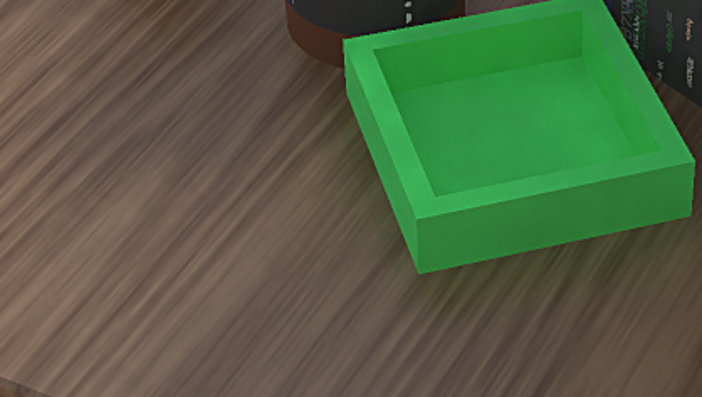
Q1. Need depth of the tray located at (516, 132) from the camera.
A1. 674mm

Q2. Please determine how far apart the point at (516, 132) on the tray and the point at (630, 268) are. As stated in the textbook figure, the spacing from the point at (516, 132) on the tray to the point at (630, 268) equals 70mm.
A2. 70mm

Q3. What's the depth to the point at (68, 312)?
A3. 626mm

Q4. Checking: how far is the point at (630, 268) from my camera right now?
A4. 627mm

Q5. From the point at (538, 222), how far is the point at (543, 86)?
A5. 76mm

